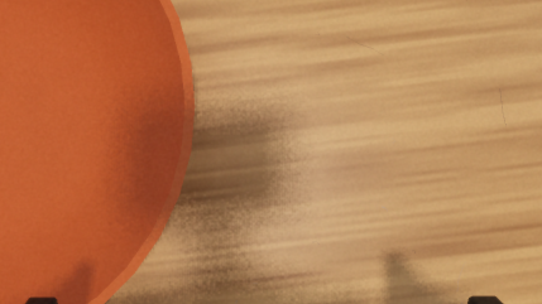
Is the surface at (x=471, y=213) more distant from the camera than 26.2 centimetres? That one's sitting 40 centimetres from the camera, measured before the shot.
Yes

